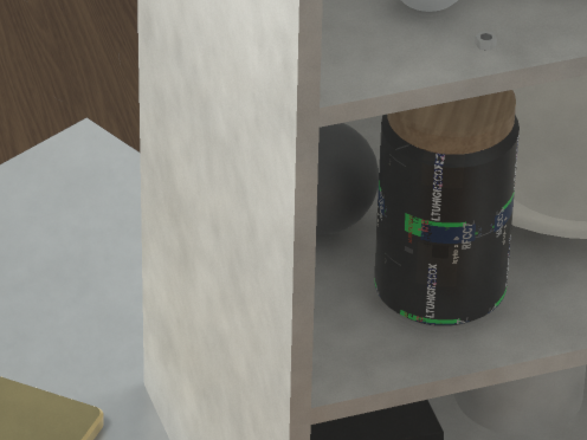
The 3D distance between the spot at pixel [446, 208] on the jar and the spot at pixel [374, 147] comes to 0.19 m.
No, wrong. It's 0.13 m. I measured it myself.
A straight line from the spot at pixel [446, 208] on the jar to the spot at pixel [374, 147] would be 0.13 m long.
